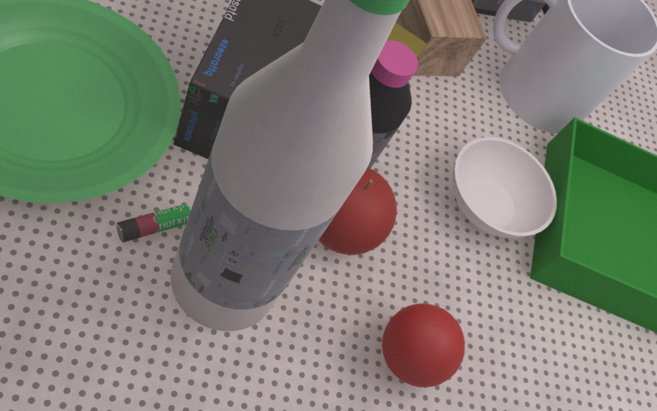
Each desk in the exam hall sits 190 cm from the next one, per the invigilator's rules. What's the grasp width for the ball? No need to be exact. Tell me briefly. Something like 5 cm.
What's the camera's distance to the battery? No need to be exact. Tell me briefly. Close to 51 cm.
